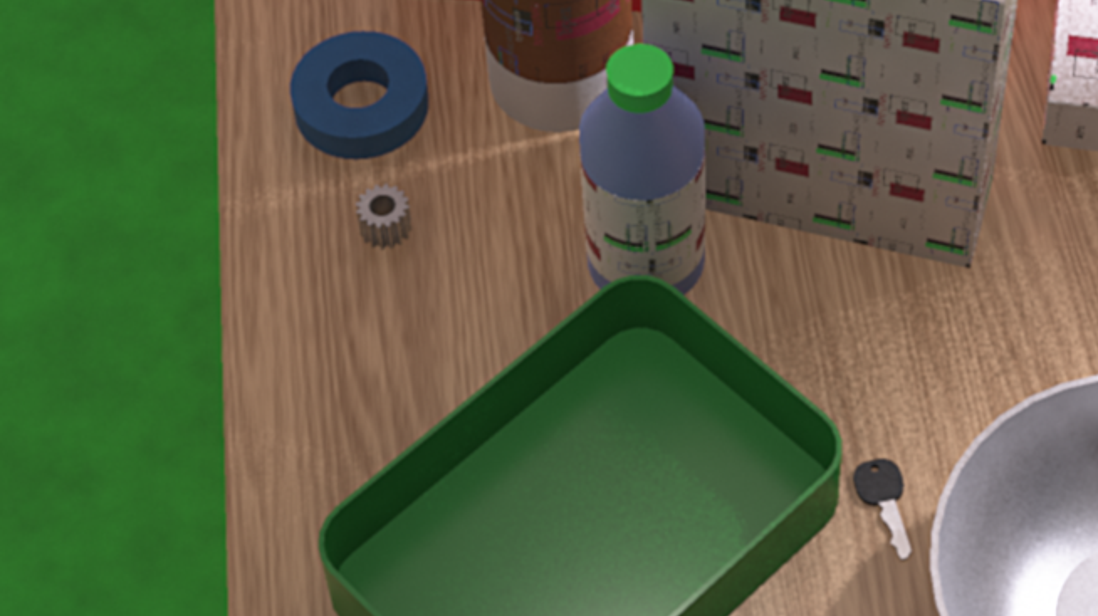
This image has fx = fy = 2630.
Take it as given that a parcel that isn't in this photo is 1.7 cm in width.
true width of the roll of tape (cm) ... 7
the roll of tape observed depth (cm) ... 133
